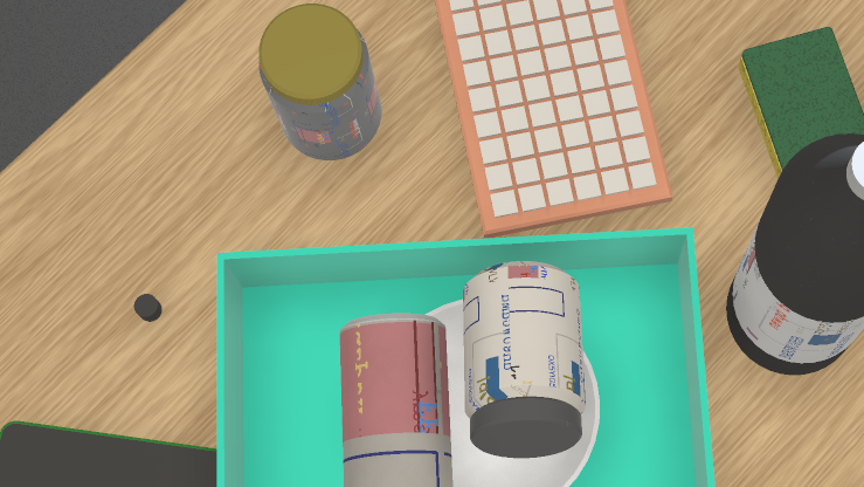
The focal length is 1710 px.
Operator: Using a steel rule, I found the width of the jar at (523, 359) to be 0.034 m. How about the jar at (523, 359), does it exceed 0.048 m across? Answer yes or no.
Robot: No
